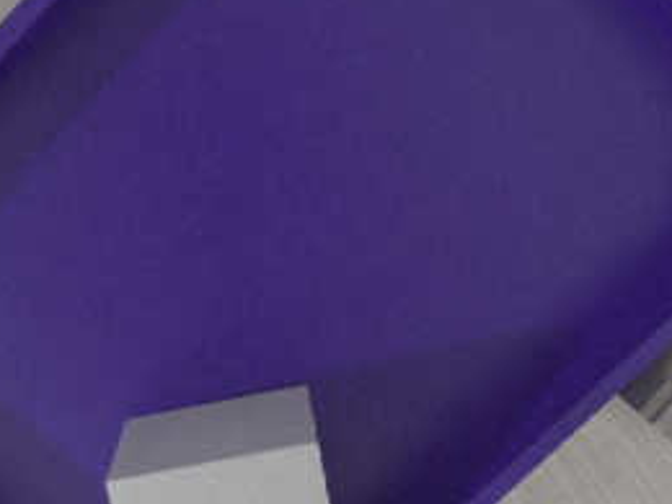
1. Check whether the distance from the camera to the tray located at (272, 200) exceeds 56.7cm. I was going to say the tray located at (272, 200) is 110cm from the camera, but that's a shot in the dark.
no
